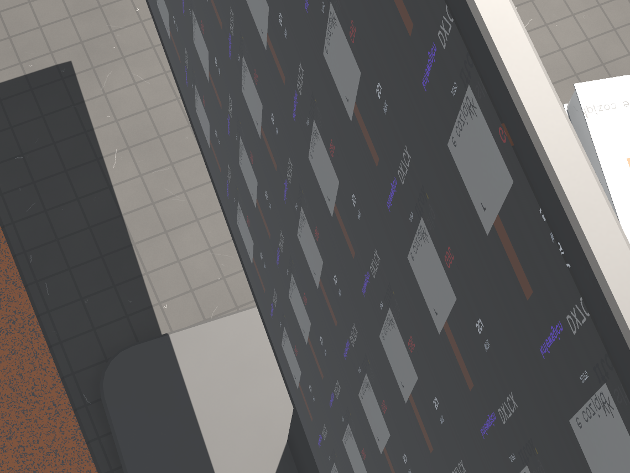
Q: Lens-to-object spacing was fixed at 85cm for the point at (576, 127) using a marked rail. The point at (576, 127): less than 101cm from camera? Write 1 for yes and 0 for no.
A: 1
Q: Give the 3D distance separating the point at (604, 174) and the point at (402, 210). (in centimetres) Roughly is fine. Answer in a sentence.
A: I get 51cm.
